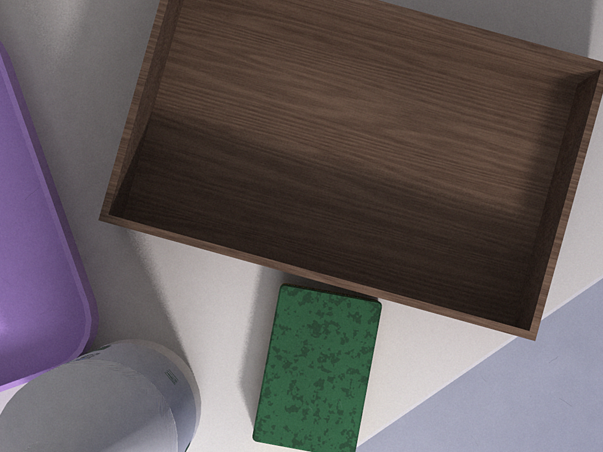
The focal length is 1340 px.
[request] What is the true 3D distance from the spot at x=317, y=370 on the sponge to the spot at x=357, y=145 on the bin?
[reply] The distance is about 0.128 meters.
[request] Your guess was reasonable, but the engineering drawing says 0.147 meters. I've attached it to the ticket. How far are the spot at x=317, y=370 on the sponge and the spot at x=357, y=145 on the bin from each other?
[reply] 0.147 meters
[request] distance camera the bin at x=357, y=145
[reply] 0.862 meters.
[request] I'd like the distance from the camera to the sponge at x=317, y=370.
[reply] The depth is 0.827 meters.
